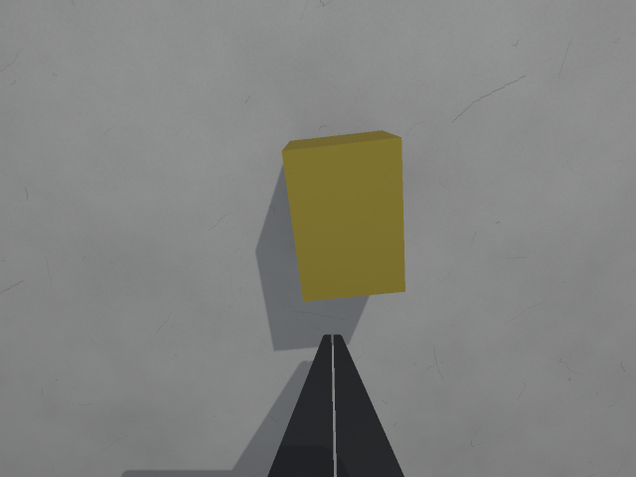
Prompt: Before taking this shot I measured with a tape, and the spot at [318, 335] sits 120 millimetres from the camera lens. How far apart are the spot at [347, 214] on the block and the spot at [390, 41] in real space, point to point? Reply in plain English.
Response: I get 47 millimetres.

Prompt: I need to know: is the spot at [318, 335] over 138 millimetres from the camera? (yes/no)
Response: no

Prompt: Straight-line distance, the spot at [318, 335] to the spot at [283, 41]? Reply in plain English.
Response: Straight line: 90 millimetres.

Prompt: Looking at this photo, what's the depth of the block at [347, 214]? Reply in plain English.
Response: That's 80 millimetres.

